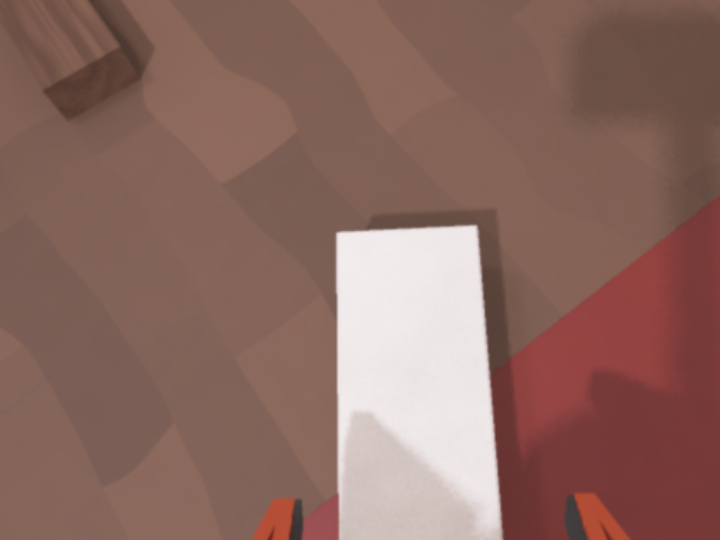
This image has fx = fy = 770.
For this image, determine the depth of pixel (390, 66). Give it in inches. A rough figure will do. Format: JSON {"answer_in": 11}
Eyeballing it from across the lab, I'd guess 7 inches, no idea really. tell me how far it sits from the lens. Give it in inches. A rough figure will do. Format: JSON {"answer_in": 11}
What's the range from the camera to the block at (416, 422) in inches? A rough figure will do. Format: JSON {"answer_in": 8}
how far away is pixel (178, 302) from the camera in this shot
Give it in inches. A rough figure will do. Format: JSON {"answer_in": 10}
